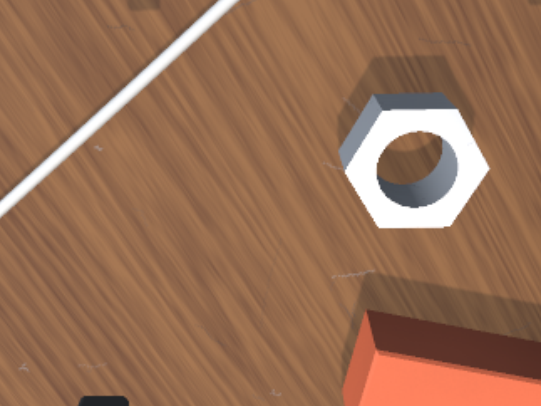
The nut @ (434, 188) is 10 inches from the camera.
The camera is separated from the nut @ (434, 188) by 10 inches.
